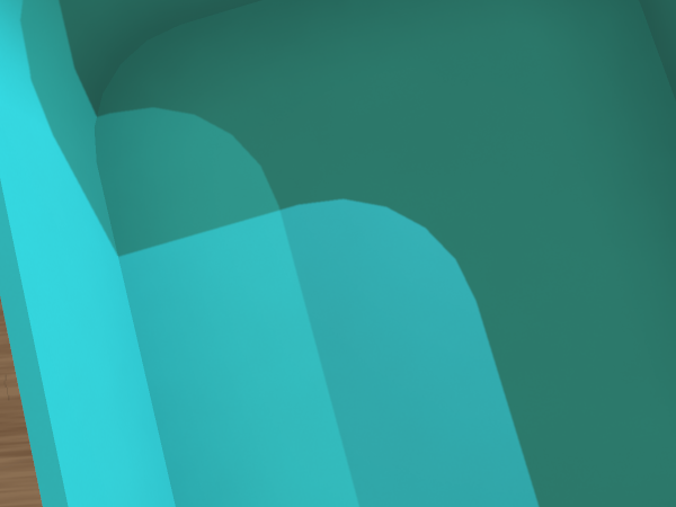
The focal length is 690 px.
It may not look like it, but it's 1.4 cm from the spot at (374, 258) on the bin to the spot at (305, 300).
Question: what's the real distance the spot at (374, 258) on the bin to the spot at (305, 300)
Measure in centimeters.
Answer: 1.4

